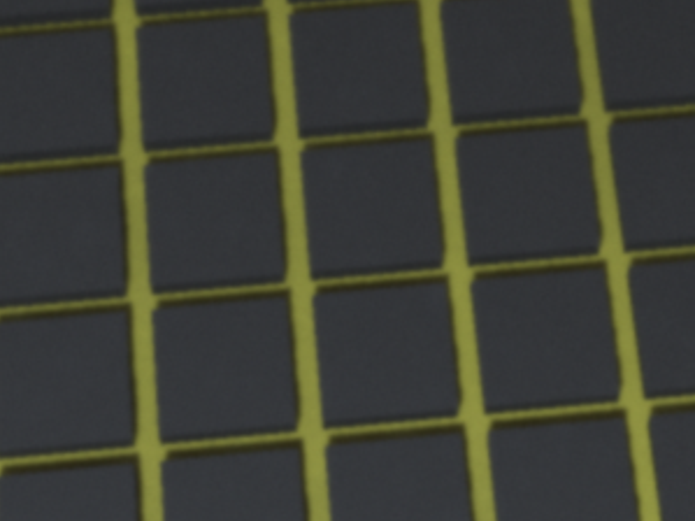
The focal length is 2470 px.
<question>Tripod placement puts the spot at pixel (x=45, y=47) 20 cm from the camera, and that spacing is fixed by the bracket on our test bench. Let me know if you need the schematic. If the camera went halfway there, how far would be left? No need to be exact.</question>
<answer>10 cm.</answer>
